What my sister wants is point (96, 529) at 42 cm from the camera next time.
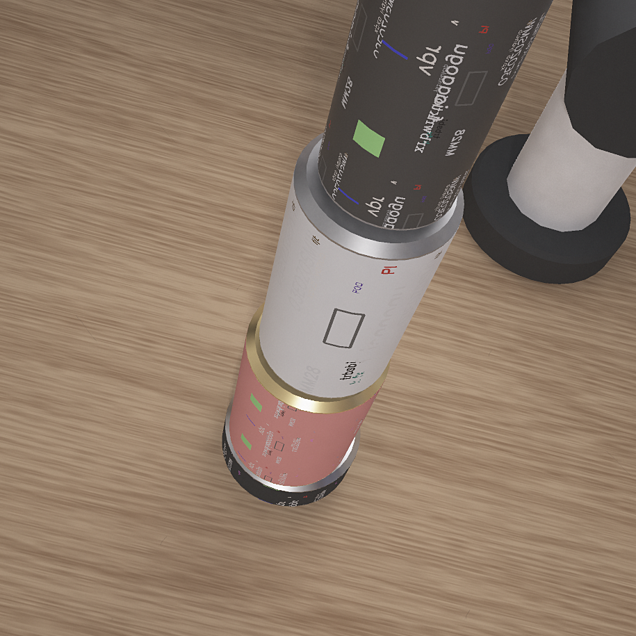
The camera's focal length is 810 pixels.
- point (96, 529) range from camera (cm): 48.2
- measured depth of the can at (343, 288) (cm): 31
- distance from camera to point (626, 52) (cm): 47.1
